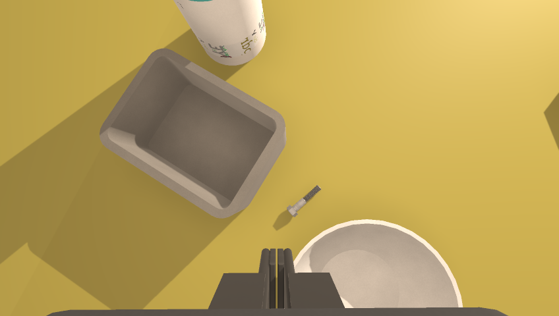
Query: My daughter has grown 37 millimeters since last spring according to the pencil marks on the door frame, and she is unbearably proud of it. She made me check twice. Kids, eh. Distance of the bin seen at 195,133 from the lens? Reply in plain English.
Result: Approximately 230 millimeters.
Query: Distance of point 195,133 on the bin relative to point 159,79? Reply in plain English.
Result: It's about 55 millimeters.
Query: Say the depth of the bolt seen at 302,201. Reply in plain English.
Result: Looks like 214 millimeters.
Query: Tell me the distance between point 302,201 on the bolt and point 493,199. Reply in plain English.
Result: 167 millimeters
